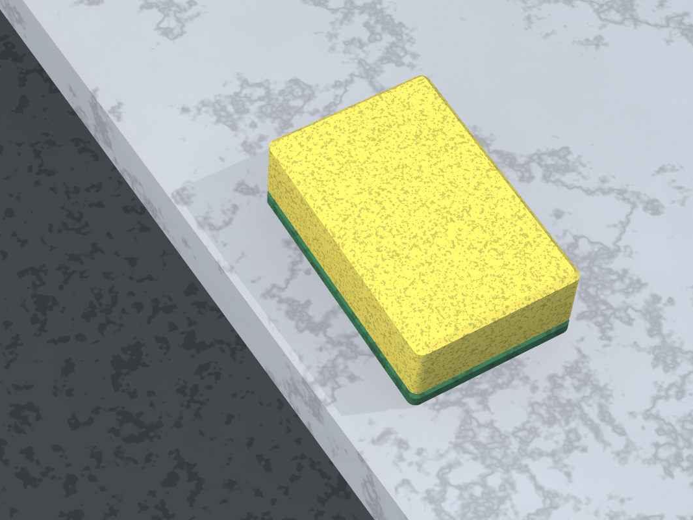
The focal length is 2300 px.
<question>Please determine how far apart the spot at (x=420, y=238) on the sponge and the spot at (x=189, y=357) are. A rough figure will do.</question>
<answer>~0.97 m</answer>
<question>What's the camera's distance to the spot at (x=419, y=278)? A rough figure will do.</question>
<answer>~0.72 m</answer>
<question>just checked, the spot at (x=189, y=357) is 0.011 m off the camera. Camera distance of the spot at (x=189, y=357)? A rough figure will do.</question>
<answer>About 1.68 m, going by the photo. Is 0.011 m a typo?</answer>
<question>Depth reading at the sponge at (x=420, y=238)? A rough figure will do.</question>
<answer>~0.72 m</answer>
